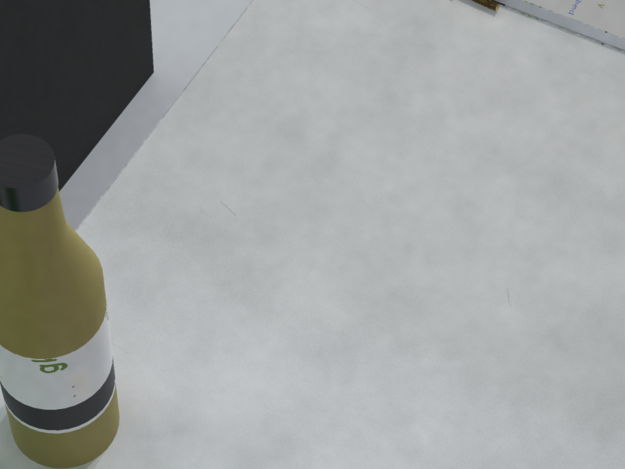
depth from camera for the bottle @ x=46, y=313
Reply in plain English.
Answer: I'd say 72.1 centimeters.
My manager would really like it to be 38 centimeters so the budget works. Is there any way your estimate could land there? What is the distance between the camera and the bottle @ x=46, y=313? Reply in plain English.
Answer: It's 72.1 centimeters away.
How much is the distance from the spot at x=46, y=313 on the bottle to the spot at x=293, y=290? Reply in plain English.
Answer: I'd say 22.3 centimeters.
